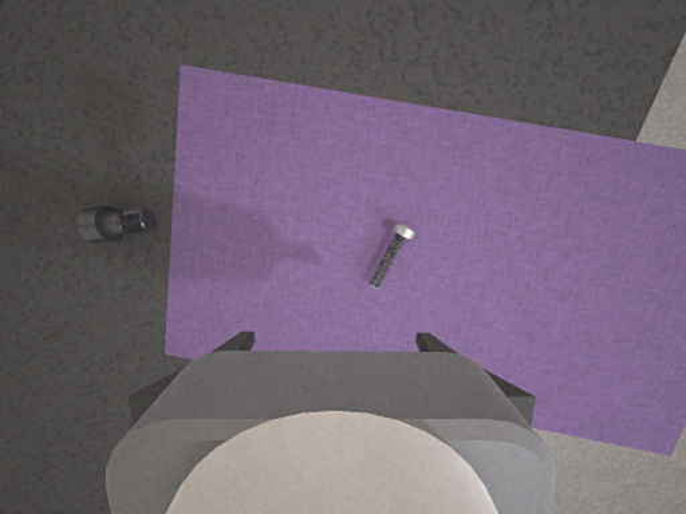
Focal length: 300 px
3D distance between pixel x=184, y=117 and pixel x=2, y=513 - 20.3 in
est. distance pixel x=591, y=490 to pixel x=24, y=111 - 69.9 in
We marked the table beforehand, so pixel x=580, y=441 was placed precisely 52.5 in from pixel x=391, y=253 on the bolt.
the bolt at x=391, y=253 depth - 9.6 in
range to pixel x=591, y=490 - 43.4 in
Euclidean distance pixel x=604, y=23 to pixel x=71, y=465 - 25.5 in
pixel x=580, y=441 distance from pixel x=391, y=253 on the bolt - 52.5 in
